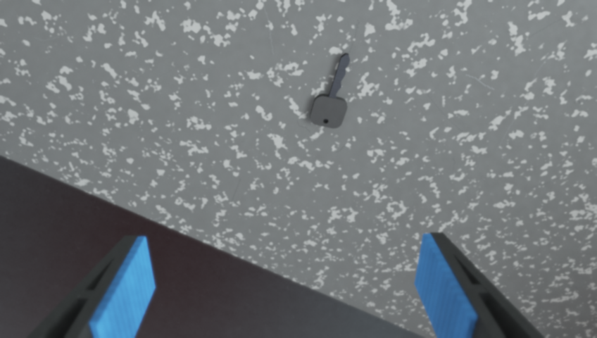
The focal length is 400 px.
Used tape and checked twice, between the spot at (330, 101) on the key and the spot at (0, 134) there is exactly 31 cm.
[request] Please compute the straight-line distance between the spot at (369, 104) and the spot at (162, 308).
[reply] Roughly 232.6 cm.
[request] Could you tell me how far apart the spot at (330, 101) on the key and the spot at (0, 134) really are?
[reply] 31 cm.
